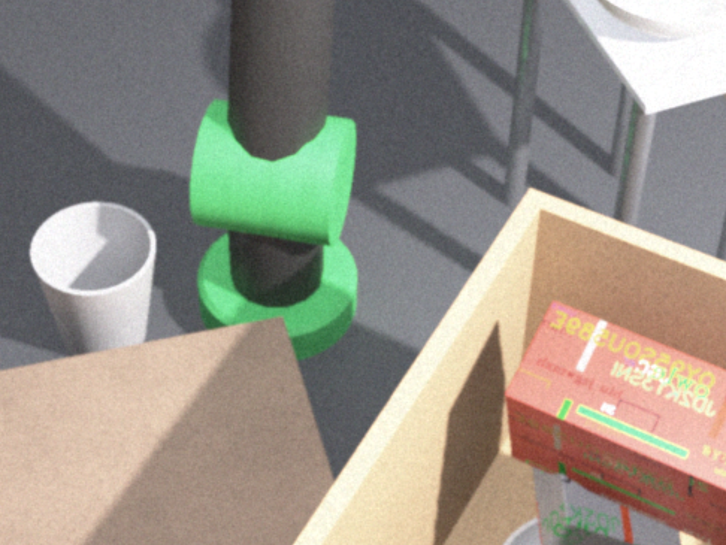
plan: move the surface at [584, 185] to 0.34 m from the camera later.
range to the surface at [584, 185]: 1.398 m
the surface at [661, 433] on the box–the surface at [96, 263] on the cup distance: 0.457 m
